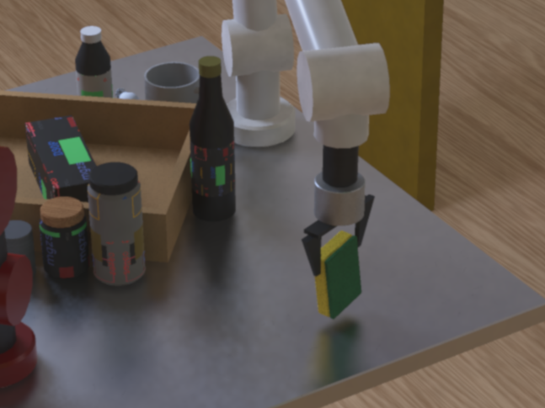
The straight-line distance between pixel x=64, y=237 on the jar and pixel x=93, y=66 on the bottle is 0.4 m.
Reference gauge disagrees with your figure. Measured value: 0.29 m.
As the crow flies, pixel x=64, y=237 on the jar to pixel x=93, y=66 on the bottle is 0.29 m.
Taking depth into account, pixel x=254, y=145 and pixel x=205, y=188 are 0.15 m apart.
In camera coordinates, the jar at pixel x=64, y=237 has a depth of 1.61 m.
